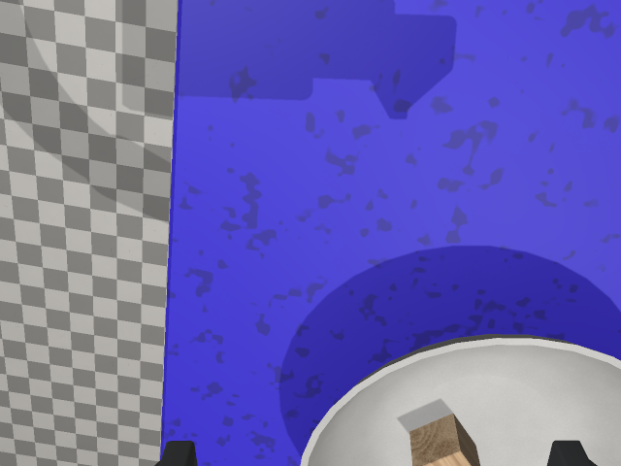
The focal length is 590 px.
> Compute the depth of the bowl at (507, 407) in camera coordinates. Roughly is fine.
The camera is 27 centimetres from the bowl at (507, 407).
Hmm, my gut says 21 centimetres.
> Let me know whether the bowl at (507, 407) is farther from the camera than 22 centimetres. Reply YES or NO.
YES
